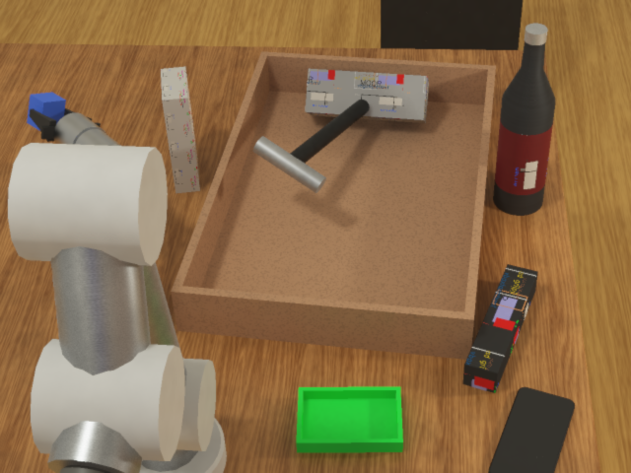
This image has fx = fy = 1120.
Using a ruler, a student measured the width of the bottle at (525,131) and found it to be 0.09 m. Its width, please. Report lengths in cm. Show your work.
Real size = 9.0 cm, as given
Answer: 9.0 cm
